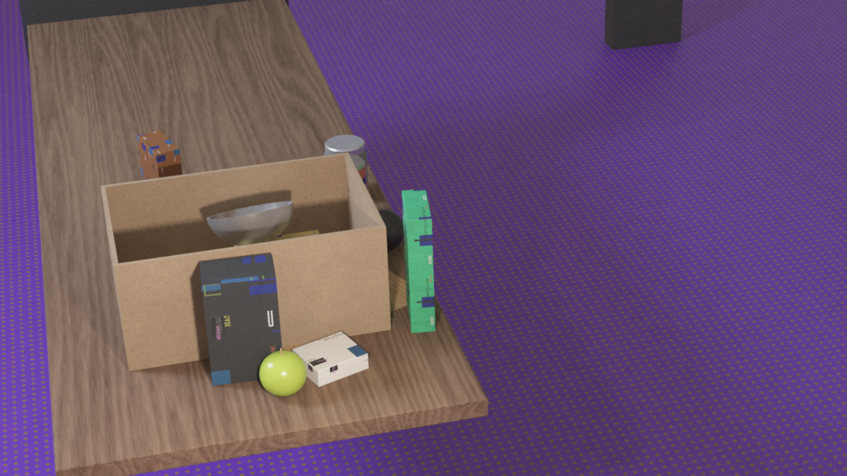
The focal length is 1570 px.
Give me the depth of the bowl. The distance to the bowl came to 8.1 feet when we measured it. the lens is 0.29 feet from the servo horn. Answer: From what you told me, 8.1 feet.
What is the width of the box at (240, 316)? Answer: 0.4 feet
